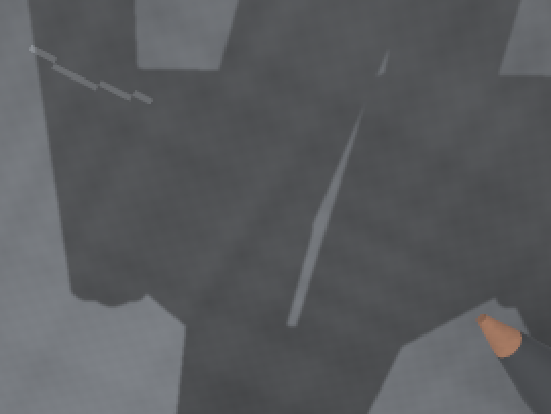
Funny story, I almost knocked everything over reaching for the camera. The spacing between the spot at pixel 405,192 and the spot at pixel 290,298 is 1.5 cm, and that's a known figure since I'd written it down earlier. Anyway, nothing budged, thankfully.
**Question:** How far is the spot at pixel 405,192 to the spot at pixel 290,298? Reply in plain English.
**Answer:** The spot at pixel 405,192 and the spot at pixel 290,298 are 1.5 cm apart.

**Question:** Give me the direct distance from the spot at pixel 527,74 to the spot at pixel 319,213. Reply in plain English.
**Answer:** Going straight from the spot at pixel 527,74 to the spot at pixel 319,213 covers 2.1 cm.

